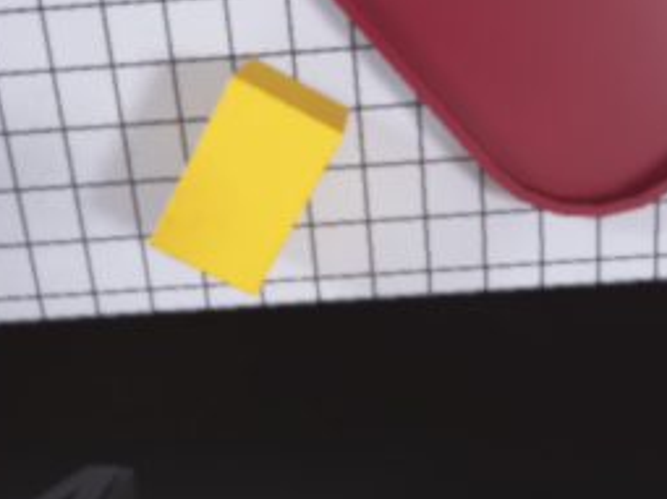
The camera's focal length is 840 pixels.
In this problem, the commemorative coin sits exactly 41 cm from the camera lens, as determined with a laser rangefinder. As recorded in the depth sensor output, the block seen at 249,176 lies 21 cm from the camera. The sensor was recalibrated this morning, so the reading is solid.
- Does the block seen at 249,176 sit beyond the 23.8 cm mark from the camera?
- No.
